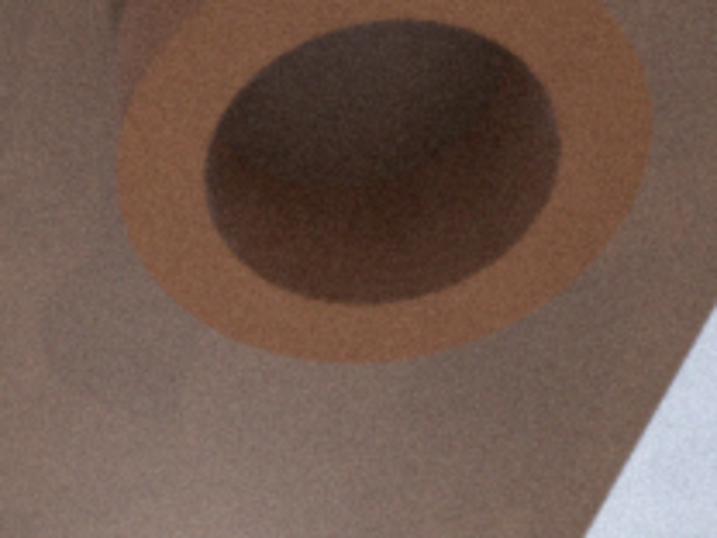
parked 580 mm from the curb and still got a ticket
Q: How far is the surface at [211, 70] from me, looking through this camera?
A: approximately 112 mm
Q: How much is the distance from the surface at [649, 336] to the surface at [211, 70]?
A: approximately 77 mm
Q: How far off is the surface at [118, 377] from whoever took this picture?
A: approximately 161 mm
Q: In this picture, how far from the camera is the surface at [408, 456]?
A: approximately 177 mm
